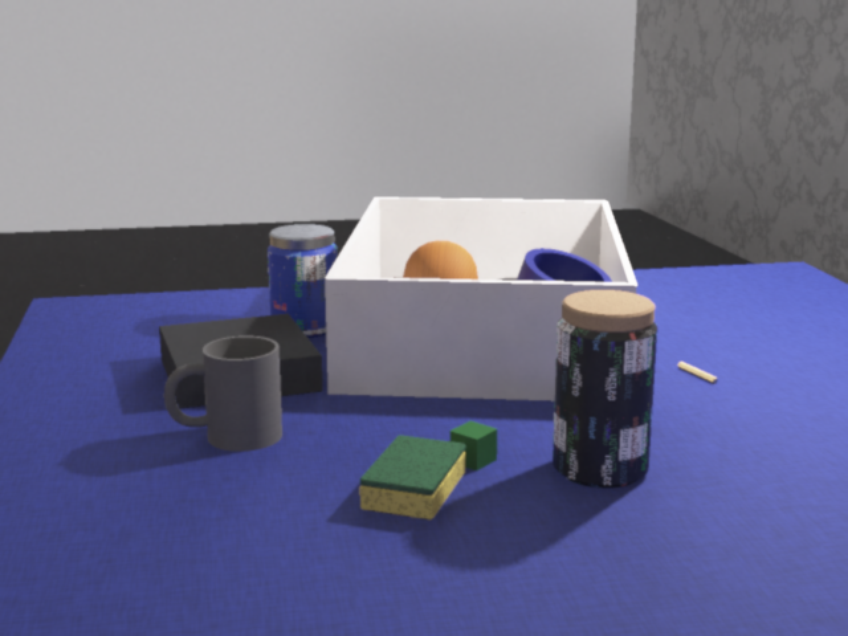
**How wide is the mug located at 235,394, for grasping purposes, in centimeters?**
10 centimeters.

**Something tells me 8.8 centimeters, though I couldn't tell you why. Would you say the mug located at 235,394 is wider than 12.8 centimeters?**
No.

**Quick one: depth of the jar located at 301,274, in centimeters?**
129.5 centimeters.

